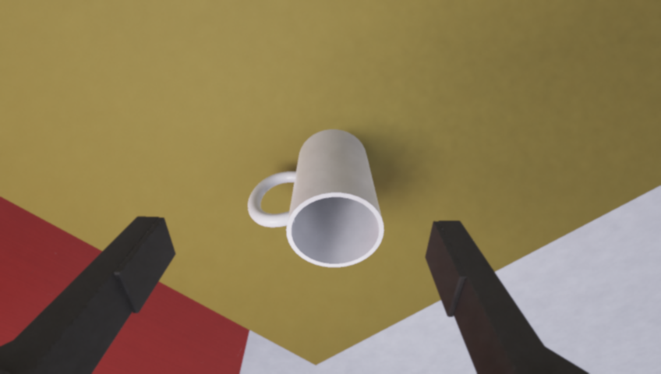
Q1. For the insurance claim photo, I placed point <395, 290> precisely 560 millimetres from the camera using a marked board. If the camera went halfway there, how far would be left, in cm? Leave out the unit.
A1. 28

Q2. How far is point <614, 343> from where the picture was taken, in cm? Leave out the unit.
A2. 229.4

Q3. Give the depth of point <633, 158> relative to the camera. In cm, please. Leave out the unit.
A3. 41.8

